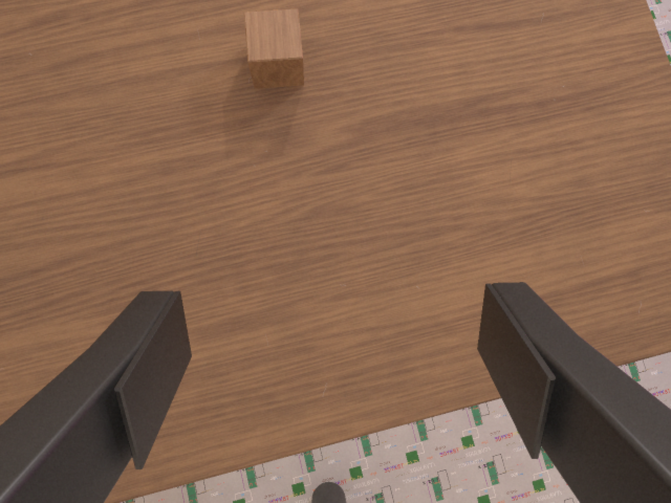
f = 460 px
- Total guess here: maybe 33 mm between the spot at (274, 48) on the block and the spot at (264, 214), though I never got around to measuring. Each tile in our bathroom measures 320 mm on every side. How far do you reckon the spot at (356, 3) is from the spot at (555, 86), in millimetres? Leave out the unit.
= 204
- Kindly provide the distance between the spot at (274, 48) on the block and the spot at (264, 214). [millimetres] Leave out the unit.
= 137
